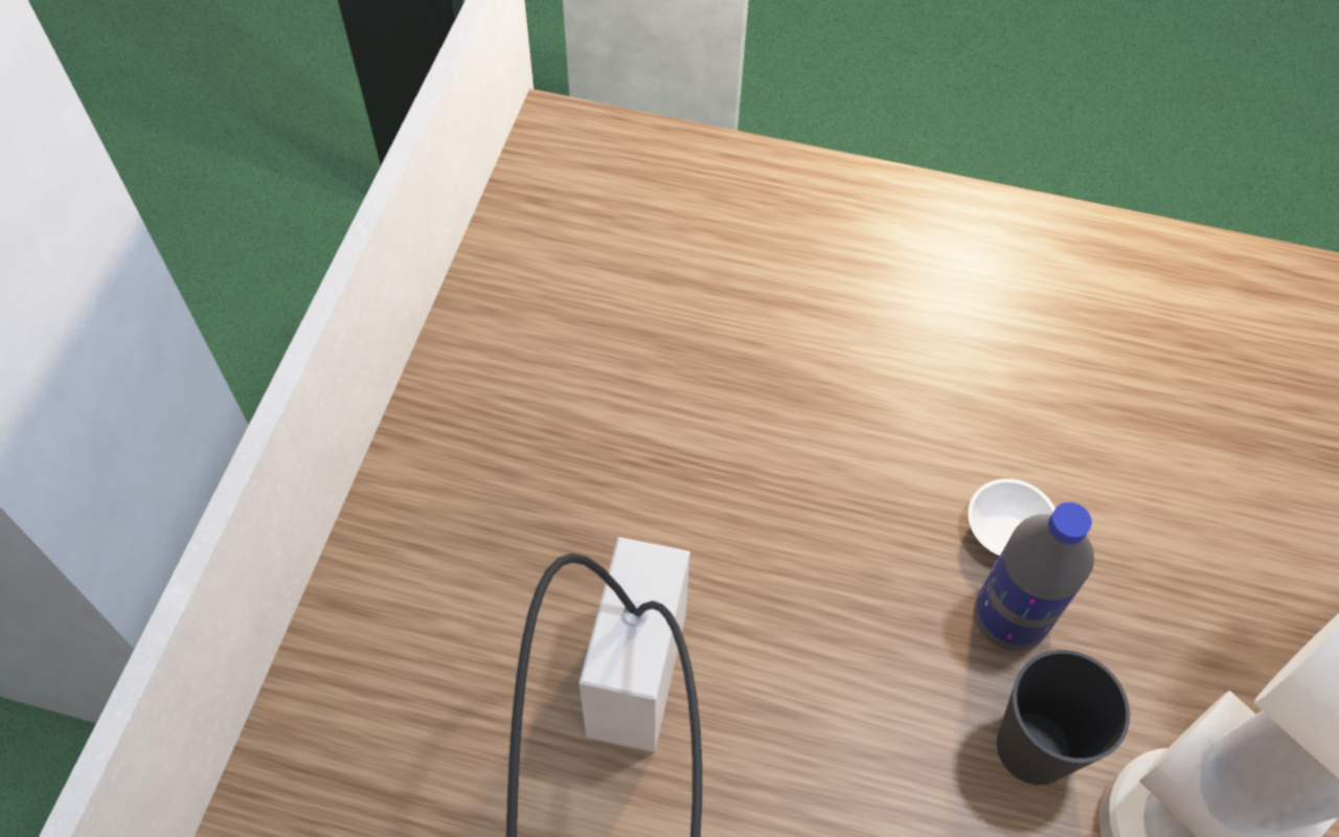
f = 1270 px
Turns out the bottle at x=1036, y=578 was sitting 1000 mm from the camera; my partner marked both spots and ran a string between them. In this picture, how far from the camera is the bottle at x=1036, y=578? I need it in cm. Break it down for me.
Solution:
Distance from the camera ≈ 100.0 cm (your figure)
So the depth is 100.0 cm.
